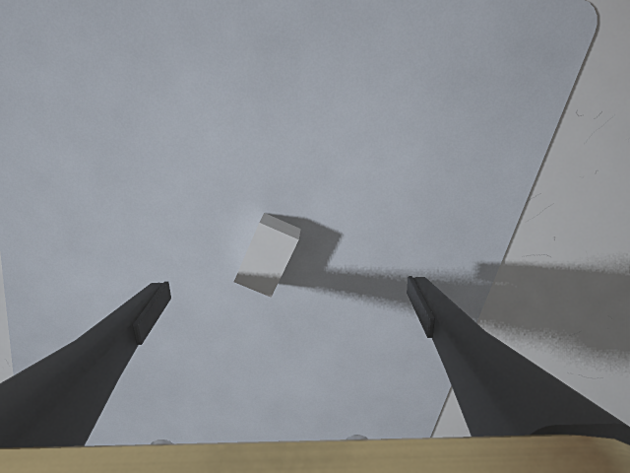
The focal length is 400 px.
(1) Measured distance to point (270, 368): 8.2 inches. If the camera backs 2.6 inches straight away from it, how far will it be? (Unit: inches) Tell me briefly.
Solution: It works out to 10.8 inches.
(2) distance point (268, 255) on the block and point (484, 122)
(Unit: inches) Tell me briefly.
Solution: I get 4.1 inches.
